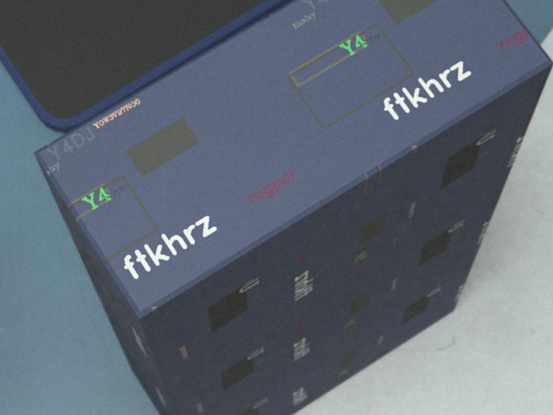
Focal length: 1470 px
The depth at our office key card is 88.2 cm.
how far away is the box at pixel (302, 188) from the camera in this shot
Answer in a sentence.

In camera coordinates, the box at pixel (302, 188) has a depth of 25.6 cm.

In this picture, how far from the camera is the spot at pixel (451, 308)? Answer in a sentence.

The camera depth at the spot at pixel (451, 308) is 41.9 cm.

